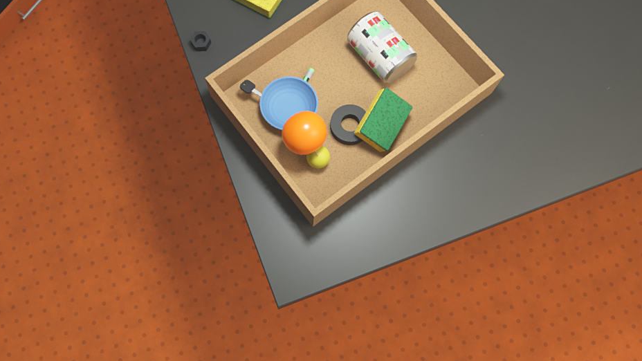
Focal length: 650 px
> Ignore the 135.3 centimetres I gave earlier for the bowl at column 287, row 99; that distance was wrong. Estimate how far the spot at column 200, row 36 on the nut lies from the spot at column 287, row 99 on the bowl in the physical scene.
20.4 centimetres.
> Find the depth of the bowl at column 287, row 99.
115.4 centimetres.
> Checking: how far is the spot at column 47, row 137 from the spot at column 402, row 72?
118.9 centimetres.
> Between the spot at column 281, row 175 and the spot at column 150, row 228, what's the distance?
87.9 centimetres.
